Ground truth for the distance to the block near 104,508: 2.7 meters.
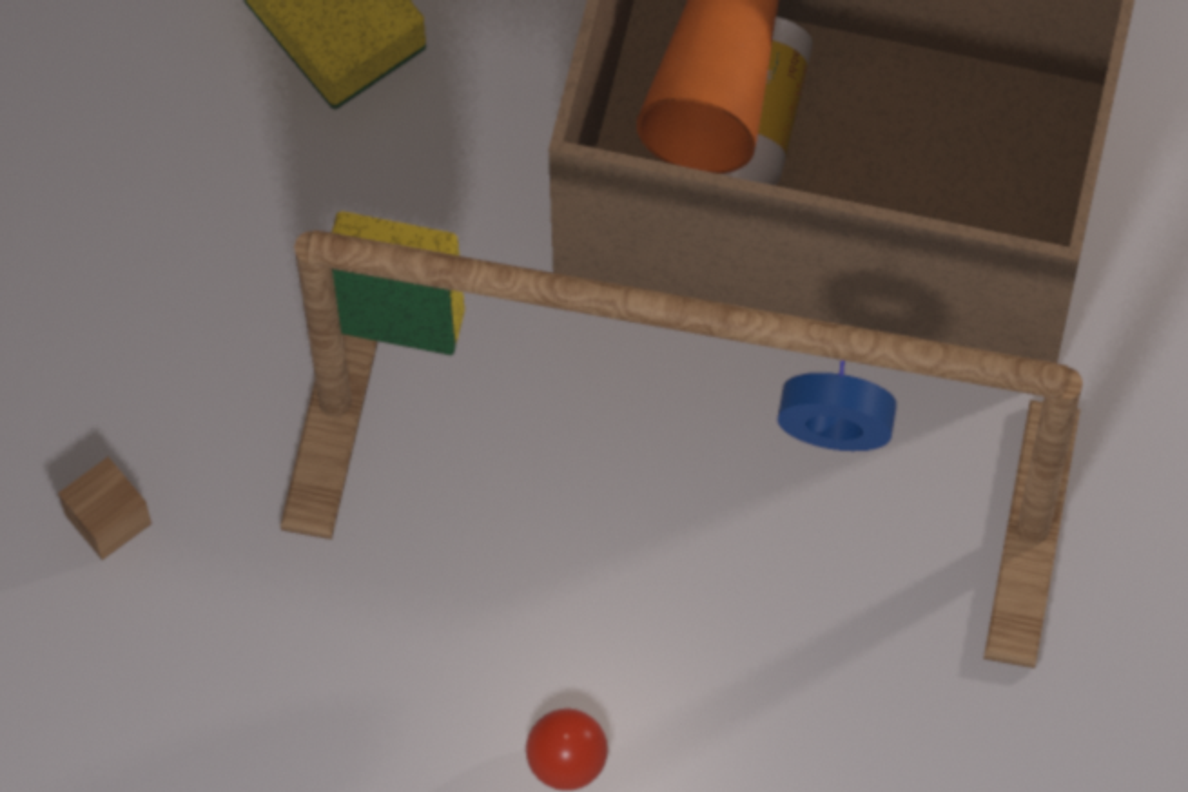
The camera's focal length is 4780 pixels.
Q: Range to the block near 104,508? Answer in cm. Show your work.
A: Distance from the camera ≈ 270.0 cm (your figure)
There's nothing to calculate: the depth is 270.0 cm.
